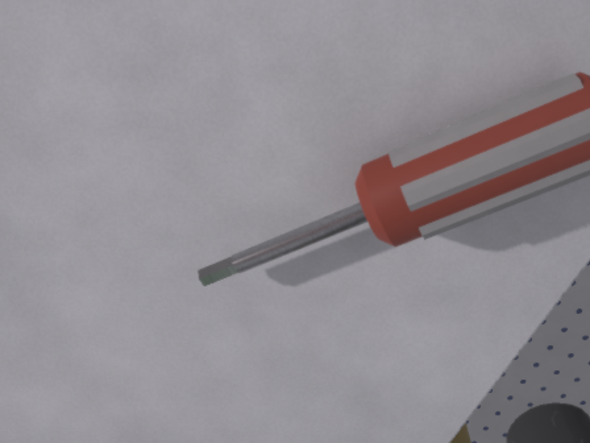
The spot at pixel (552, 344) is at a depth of 1282 mm.
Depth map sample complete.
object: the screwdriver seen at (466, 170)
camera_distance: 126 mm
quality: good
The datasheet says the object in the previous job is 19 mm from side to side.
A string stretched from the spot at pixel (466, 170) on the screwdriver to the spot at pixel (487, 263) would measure 45 mm.
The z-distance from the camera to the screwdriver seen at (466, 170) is 126 mm.
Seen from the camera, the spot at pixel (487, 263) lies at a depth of 162 mm.
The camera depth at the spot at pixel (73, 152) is 152 mm.
